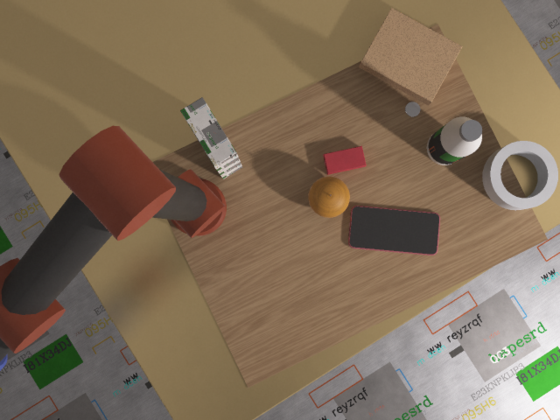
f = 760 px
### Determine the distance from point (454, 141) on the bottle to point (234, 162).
13 inches

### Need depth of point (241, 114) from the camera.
50 inches

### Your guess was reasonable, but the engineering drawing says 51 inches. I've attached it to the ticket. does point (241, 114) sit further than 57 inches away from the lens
No

